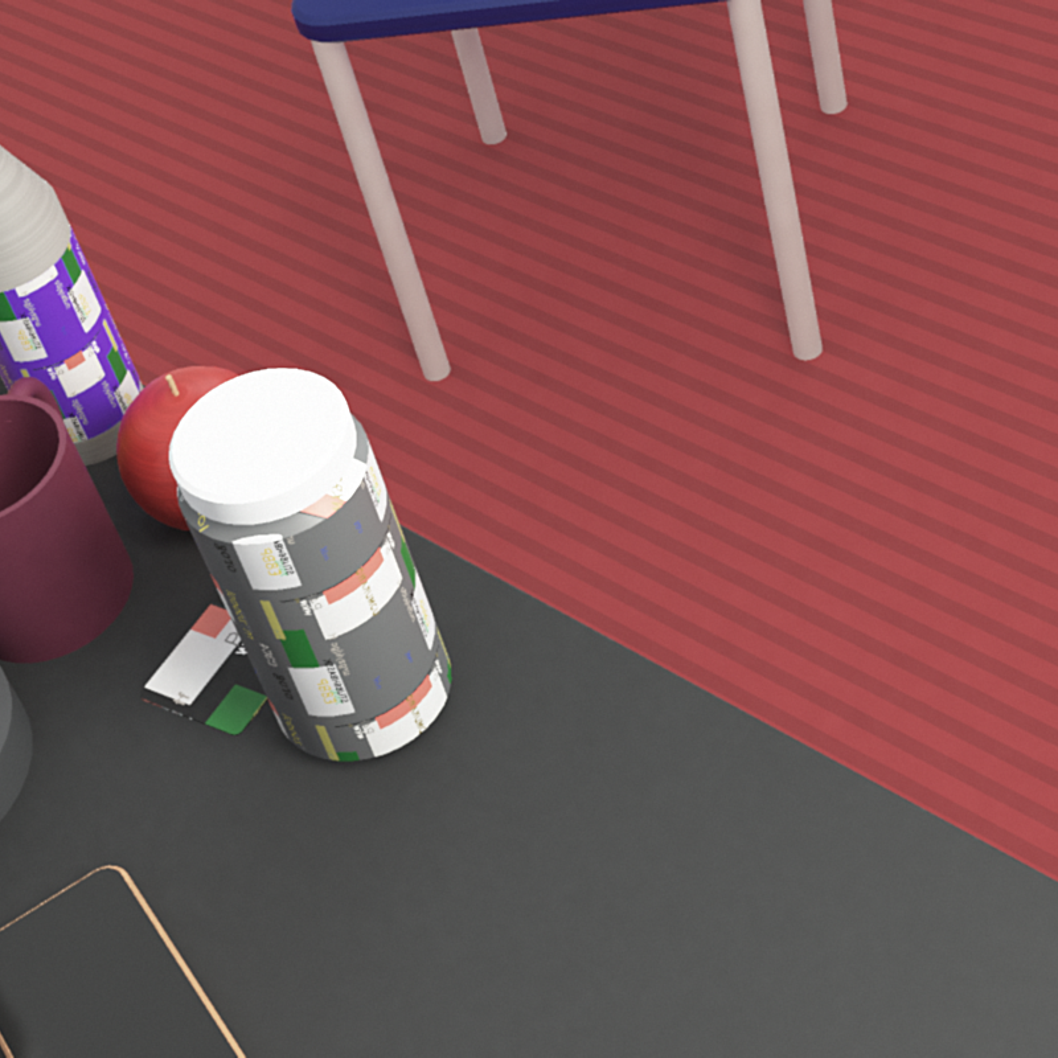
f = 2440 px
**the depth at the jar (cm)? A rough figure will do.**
87

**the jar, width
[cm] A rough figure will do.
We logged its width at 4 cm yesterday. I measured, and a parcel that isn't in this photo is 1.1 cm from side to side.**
4

